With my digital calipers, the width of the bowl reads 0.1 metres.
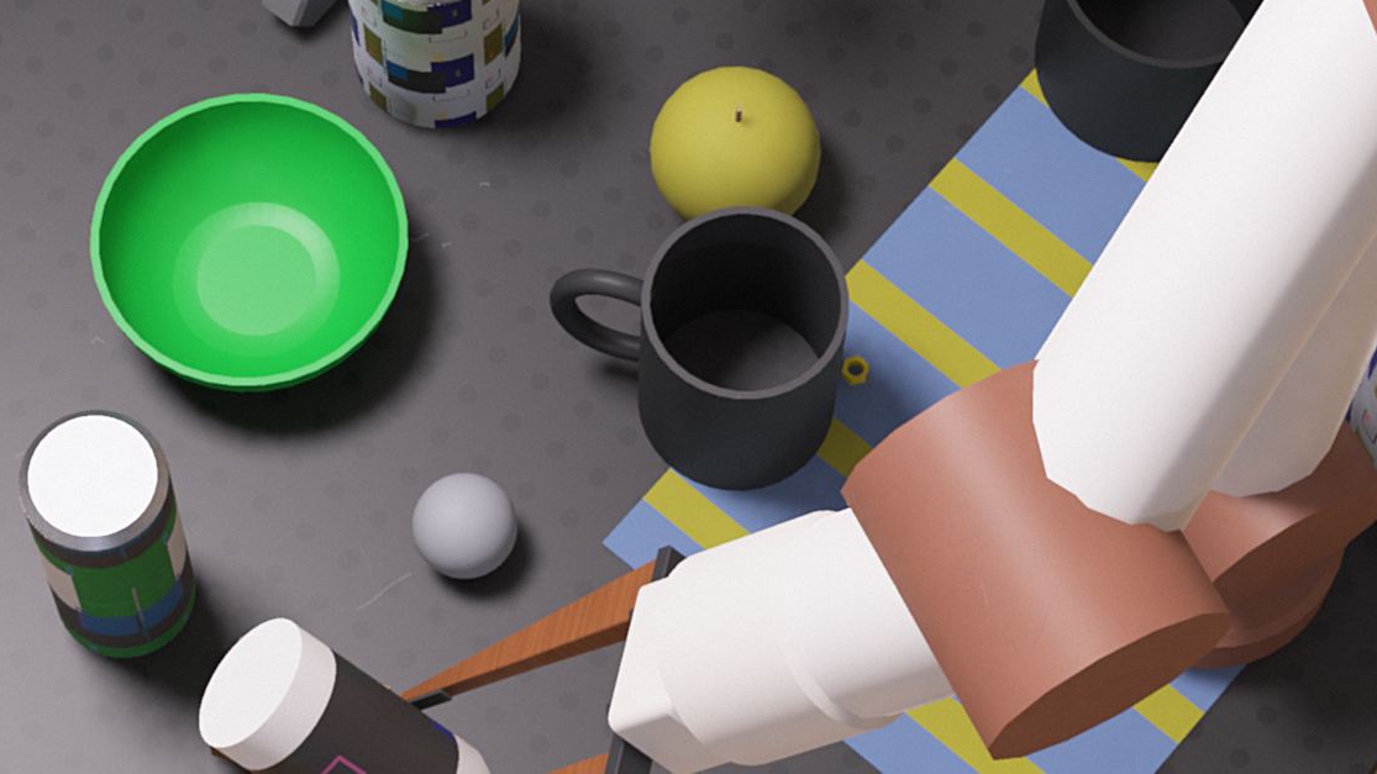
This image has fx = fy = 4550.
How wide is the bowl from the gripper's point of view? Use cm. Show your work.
Real size: about 10.0 cm (as stated)
Answer: 10.0 cm
